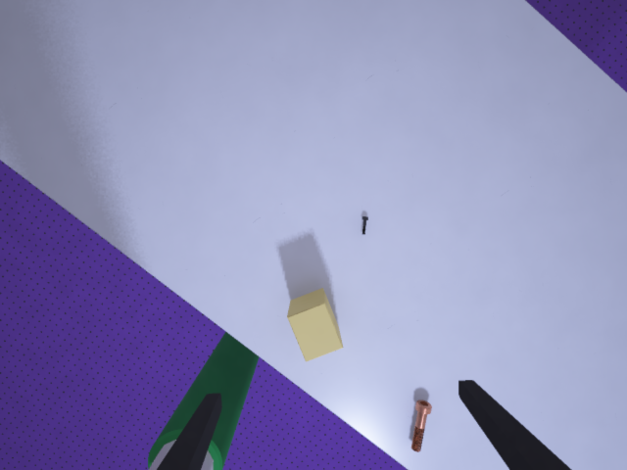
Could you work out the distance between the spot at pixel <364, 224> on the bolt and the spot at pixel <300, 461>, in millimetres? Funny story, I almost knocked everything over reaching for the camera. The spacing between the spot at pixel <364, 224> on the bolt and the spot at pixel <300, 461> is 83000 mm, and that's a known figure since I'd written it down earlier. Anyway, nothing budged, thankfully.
About 1060 mm, going by the photo. Is 83000 mm a typo?
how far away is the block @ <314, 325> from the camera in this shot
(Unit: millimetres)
365 mm
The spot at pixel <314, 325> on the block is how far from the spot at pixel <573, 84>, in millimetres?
396 mm
